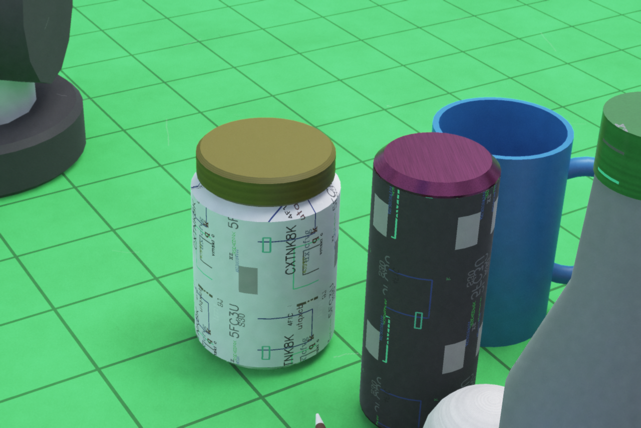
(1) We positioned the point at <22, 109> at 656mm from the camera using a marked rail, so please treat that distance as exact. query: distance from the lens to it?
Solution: 656mm
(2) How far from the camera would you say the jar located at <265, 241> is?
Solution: 476mm
